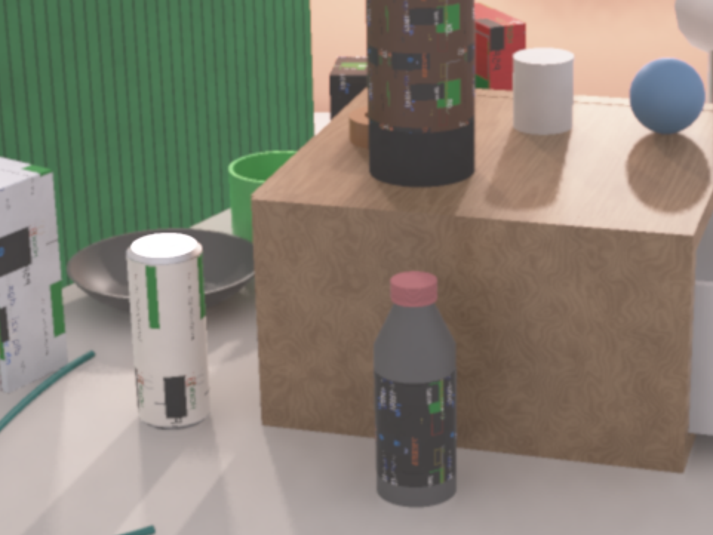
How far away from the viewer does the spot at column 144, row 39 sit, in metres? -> 2.07m
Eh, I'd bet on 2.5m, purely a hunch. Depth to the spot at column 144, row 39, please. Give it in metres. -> 2.07m
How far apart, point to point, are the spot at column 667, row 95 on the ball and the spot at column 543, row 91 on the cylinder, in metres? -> 0.09m
